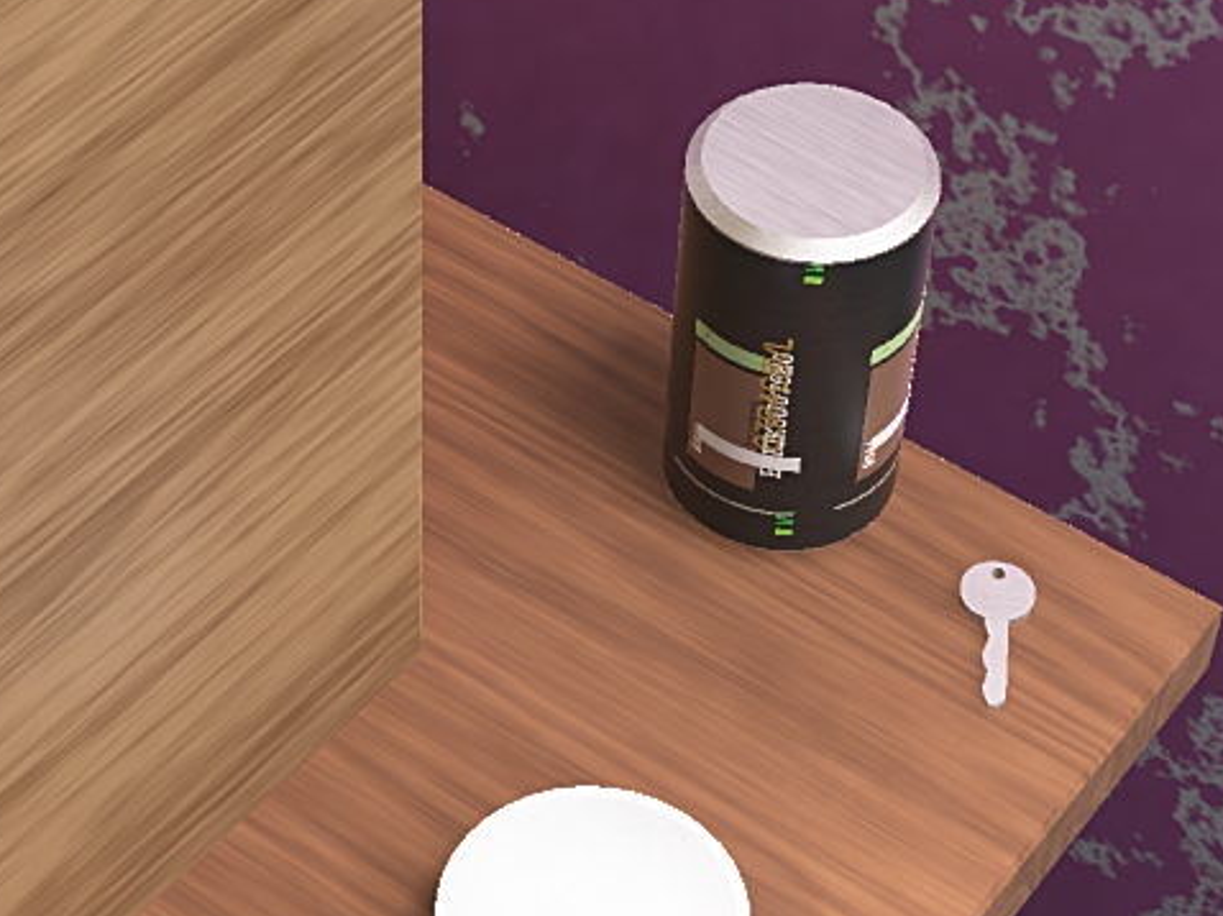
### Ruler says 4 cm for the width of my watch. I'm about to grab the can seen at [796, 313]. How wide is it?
6.4 cm

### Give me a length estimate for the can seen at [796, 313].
13.2 cm

